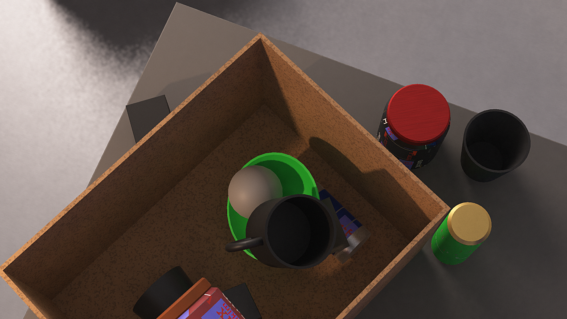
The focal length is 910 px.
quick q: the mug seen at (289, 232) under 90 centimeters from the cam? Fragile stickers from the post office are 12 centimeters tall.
No.
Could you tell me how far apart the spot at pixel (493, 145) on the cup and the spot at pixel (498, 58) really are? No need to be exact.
Approximately 110 centimeters.
